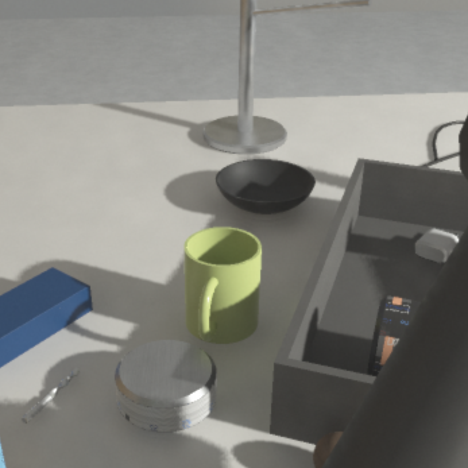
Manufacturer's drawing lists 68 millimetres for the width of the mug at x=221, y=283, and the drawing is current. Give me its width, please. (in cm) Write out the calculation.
True size = 6.8 cm (as stated)
Answer: 6.8 cm
